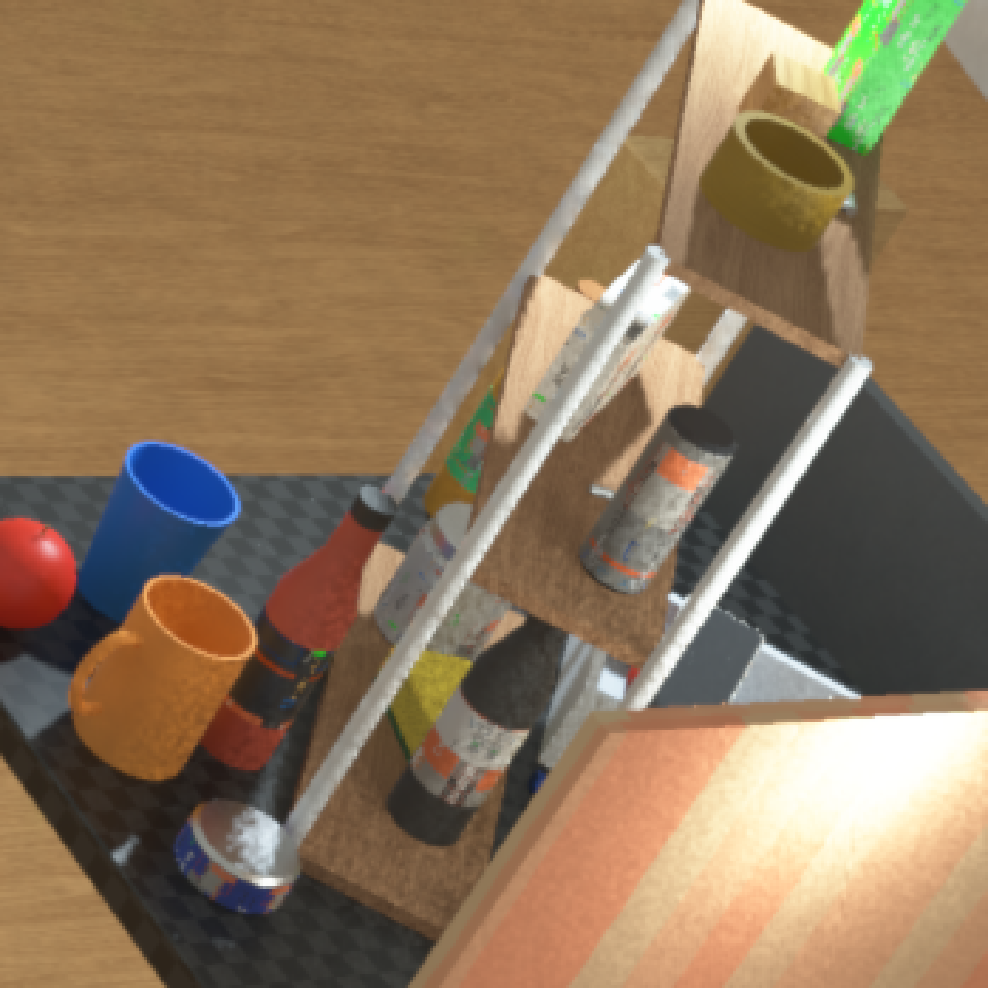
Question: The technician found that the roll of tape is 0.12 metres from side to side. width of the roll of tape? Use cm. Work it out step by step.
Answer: True size = 12.0 cm (given)
There's nothing to calculate: the width is 12.0 cm.
